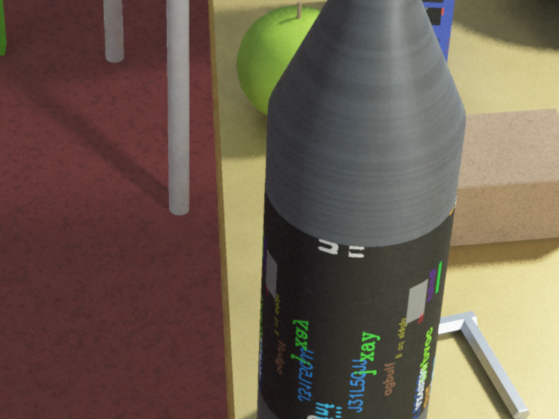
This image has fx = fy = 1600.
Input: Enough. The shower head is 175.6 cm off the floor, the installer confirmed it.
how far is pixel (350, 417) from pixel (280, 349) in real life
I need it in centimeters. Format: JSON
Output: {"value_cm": 4.1}
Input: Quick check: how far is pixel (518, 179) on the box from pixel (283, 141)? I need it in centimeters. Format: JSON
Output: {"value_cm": 25.3}
